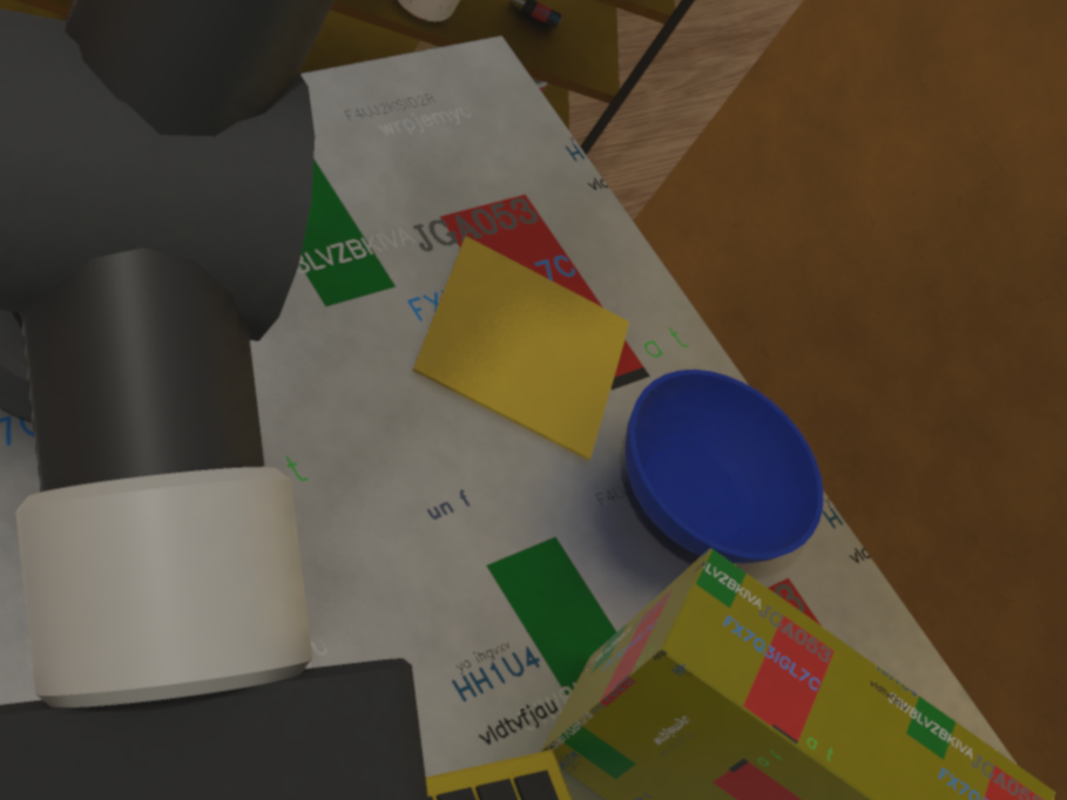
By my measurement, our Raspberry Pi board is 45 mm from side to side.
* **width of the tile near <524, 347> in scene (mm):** 99
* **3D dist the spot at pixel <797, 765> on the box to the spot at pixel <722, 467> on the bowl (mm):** 235
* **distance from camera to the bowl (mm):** 855
